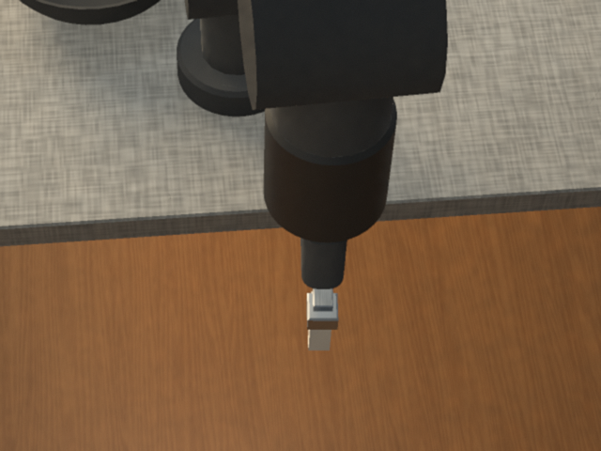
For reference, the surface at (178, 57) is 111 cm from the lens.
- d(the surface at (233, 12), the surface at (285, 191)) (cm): 41
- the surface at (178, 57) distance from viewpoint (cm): 111
